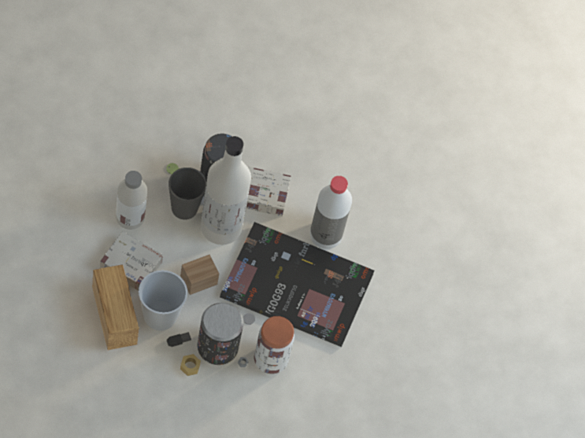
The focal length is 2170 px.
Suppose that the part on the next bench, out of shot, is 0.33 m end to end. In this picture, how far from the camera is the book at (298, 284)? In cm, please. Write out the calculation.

True size: about 23.6 cm
Edges: (237, 259), (358, 308)
Apparent size = sqrt((358 - 237)^2 + (308 - 259)^2) = 131 px
Distance from the camera = focal length * true size / apparent size = 2170 * 23.6 / 131 = 390.9 cm
